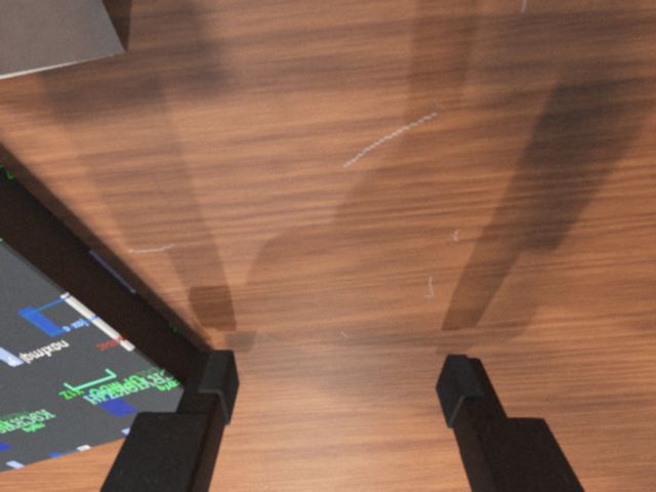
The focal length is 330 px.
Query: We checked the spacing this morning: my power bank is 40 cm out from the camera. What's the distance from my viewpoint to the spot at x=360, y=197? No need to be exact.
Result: 11 cm
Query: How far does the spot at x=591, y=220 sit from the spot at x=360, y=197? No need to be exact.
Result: 8 cm
